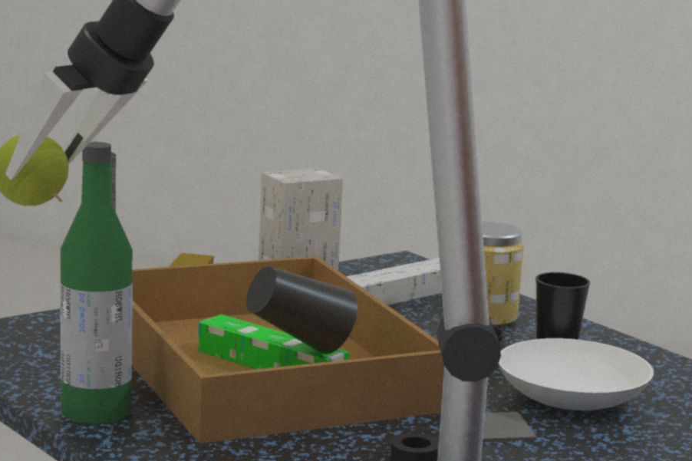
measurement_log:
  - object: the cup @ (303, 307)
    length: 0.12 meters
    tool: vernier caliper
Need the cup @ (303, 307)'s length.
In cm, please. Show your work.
Actual size ≈ 12.0 cm (given)
Answer: 12.0 cm
